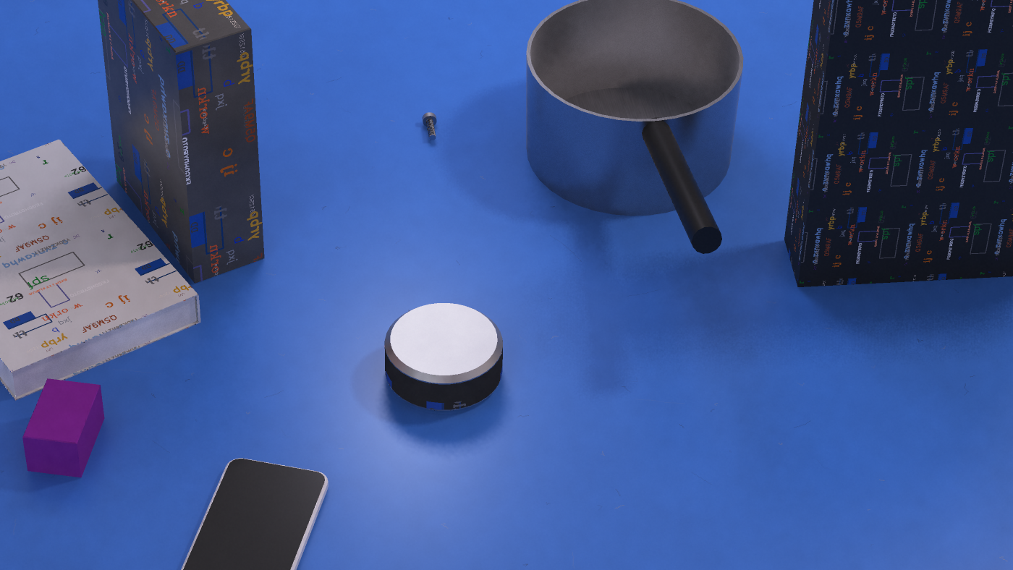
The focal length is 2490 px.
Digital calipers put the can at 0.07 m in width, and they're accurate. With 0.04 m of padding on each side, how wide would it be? It works out to 0.15 m.
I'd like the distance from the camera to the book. 1.54 m.
